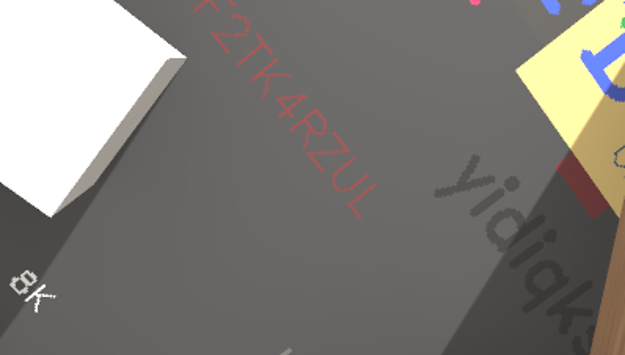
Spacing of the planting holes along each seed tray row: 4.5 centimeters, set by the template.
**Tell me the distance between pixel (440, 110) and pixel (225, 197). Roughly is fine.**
6 centimeters.

